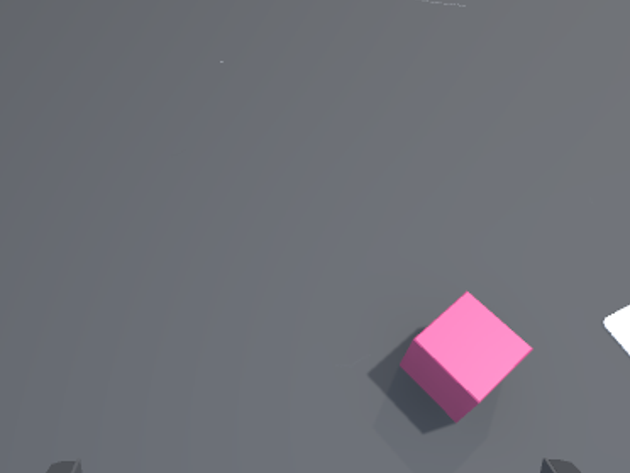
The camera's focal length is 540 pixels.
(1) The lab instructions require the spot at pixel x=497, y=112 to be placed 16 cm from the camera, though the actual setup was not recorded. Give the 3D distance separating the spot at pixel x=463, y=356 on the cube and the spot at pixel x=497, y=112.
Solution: About 15.6 cm.
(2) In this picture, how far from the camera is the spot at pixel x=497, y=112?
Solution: About 29.6 cm.
